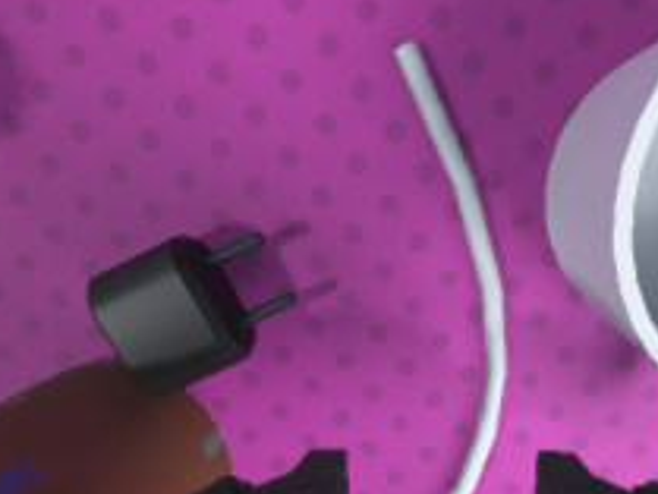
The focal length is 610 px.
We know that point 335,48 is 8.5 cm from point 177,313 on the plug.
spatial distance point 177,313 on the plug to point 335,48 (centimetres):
8.5
